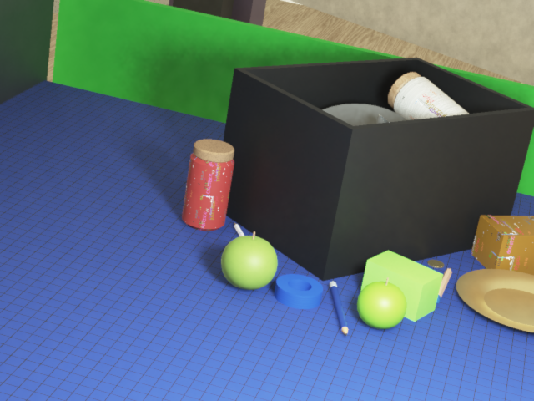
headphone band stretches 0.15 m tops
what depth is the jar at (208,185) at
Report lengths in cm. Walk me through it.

Physical span ≈ 13.2 cm
Edges: (202, 230), (215, 139)
Apparent span = √((215 − 202)² + (230 − 139)²) = 92 px
Focal length ≈ 1150 px
Depth = focal length × physical span ÷ apparent span = 1150 × 13.2 ÷ 92 = 165.0 cm
